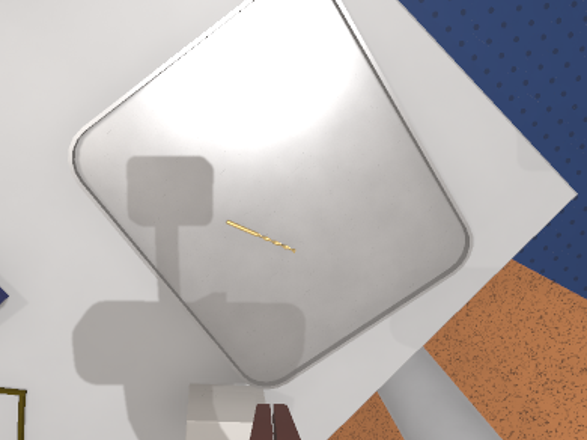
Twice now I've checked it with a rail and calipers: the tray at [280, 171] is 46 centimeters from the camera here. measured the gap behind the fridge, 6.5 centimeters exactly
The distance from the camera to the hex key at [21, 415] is 47.3 centimeters.
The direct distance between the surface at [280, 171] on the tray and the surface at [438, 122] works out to 15.5 centimeters.
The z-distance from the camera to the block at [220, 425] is 44.6 centimeters.
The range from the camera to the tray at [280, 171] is 46 centimeters.
